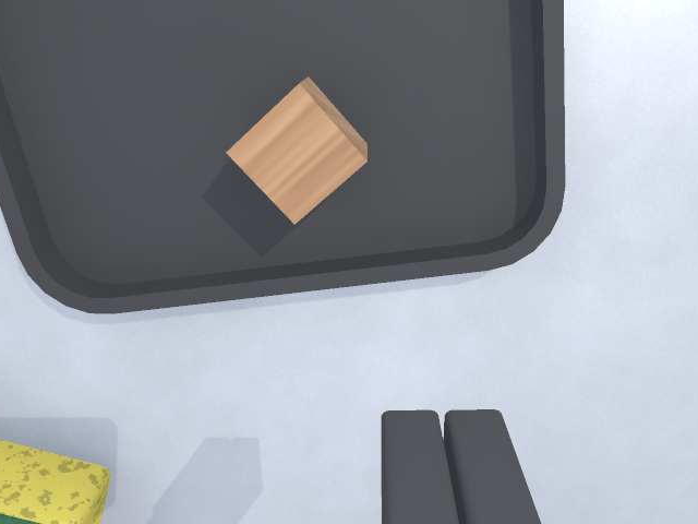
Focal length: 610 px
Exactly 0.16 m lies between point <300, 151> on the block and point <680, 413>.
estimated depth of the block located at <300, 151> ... 0.15 m
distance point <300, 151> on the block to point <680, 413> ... 0.16 m
